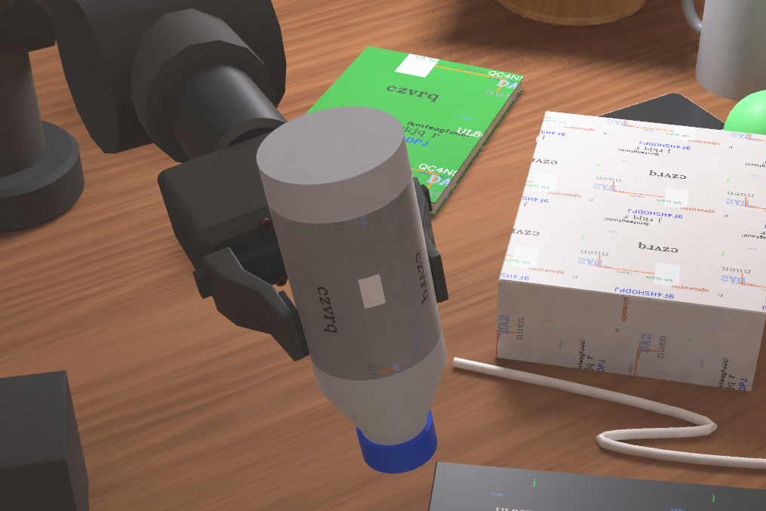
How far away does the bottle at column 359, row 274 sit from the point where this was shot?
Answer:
464 mm
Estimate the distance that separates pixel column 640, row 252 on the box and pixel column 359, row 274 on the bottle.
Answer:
423 mm
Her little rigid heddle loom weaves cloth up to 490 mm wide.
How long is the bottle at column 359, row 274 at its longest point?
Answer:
143 mm
